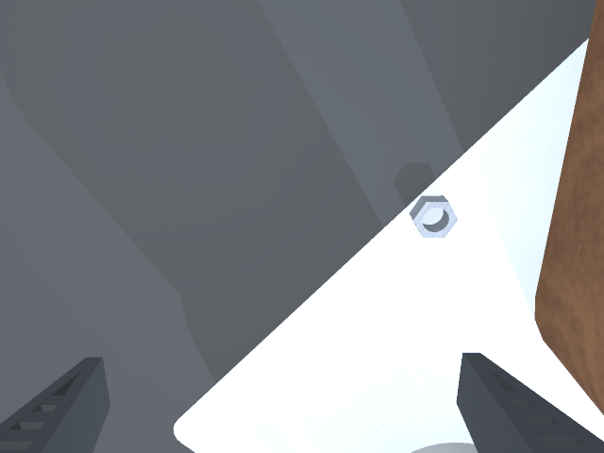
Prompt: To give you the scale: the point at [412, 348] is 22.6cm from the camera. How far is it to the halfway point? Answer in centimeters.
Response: 11.3cm.

